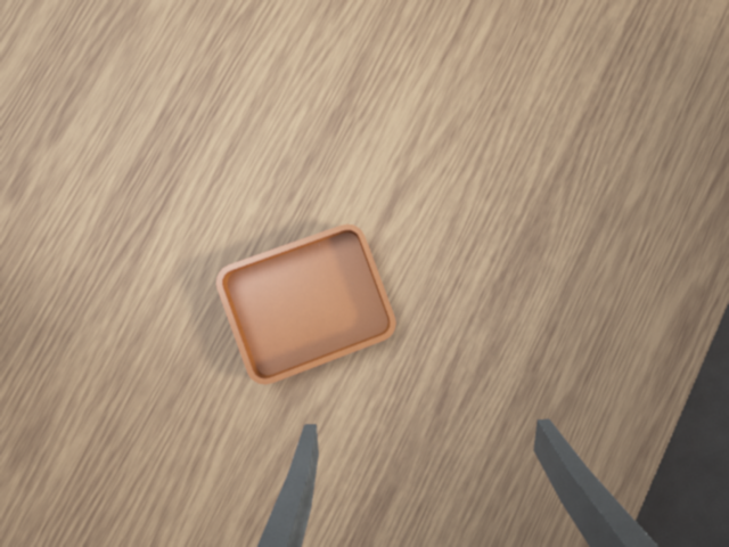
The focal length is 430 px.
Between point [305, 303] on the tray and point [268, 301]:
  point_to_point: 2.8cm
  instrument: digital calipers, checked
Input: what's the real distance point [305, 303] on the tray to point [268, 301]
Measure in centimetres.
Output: 2.8
